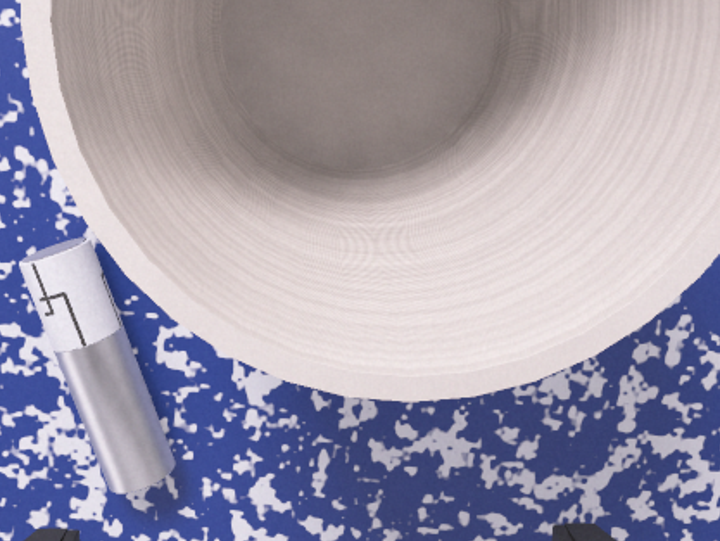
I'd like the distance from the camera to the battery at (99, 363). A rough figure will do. 18 centimetres
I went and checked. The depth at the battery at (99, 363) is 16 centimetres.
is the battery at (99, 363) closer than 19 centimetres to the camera Yes
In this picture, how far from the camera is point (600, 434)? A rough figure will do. 18 centimetres
